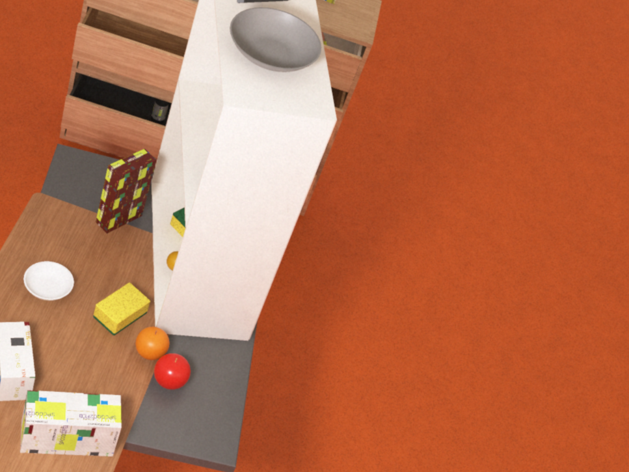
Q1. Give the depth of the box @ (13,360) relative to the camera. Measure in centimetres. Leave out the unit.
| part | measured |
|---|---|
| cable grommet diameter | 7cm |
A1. 215

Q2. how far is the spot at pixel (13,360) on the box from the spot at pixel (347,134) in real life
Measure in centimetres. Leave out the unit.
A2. 223

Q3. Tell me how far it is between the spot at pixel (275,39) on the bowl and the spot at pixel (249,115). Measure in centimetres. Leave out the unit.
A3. 20

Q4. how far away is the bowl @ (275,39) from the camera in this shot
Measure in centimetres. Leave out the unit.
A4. 209

